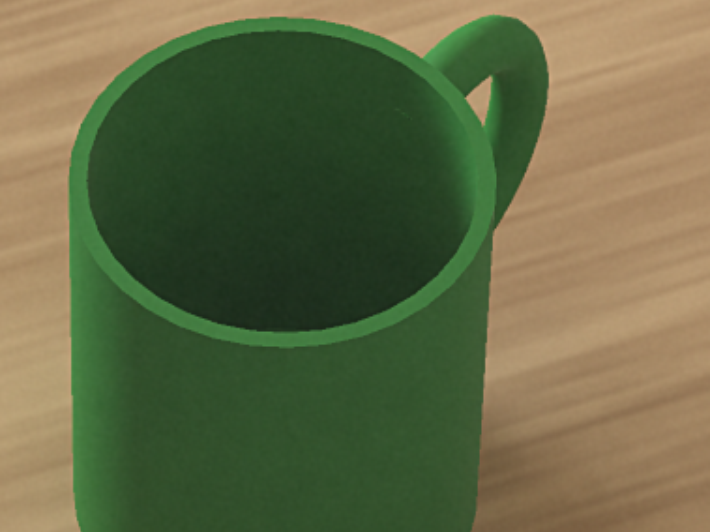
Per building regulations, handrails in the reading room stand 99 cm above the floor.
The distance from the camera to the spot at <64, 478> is 116.9 cm.
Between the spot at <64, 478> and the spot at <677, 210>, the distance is 12.5 cm.
